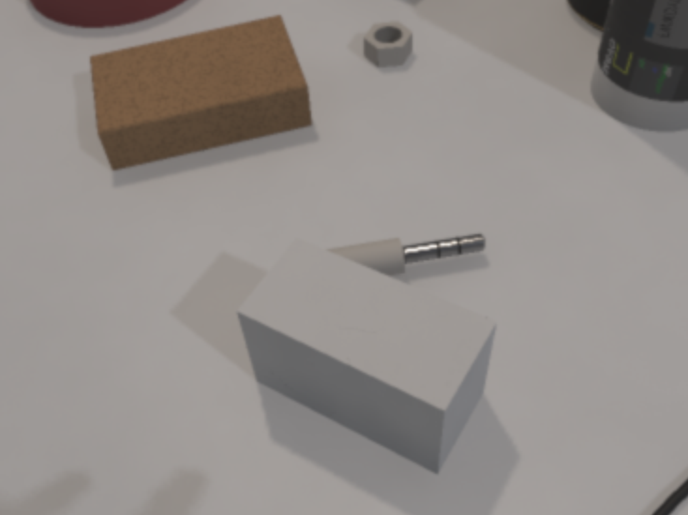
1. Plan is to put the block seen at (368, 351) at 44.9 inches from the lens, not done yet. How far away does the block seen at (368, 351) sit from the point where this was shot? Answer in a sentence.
The scene depth at the block seen at (368, 351) is 8.2 inches.
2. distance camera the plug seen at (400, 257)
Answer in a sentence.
The distance from the camera to the plug seen at (400, 257) is 10.5 inches.
